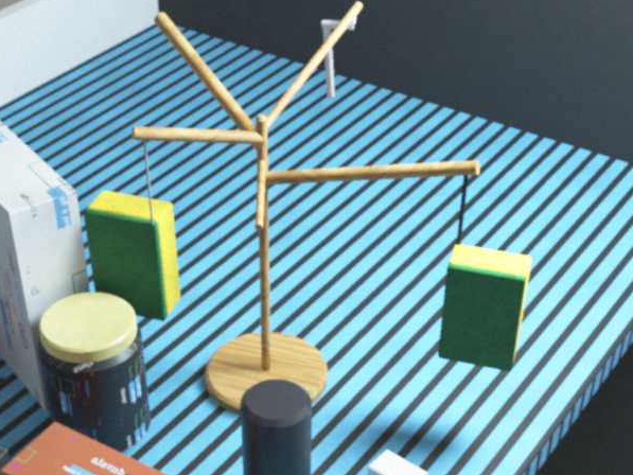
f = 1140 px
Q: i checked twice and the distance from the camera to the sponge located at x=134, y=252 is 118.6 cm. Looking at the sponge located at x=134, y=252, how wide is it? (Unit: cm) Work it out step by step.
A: Depth ≈ 118.6 cm (as stated)
Opposite edges: (91, 259), (175, 252)
Span in the image = √((175 − 91)² + (259 − 252)²) = 84 px
True span = depth × span in the image / focal length = 118.6 × 84 / 1140 = 8.7 cm
